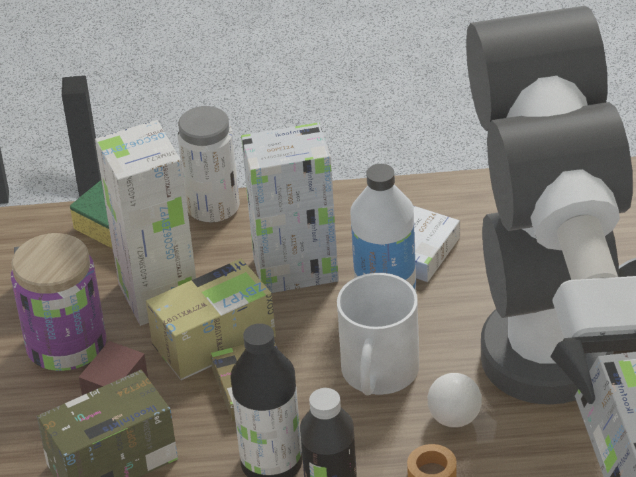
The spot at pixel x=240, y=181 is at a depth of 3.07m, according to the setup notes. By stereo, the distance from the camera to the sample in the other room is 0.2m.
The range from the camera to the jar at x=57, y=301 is 1.74m.
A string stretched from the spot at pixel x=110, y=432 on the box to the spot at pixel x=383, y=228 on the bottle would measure 0.29m.
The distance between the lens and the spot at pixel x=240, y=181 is 3.07m.
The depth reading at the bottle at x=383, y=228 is 1.76m.
